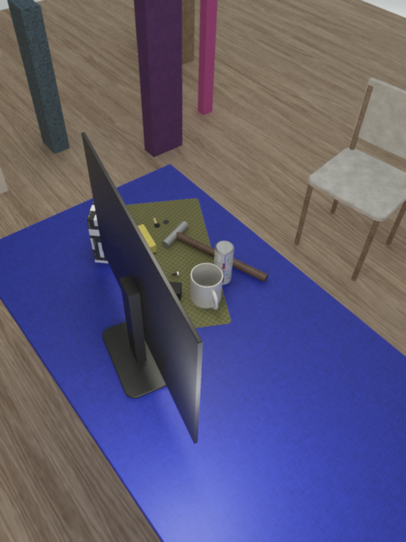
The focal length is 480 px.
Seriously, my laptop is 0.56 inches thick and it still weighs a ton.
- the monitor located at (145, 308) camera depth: 40.2 inches.
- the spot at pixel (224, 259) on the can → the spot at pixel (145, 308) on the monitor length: 14.3 inches.
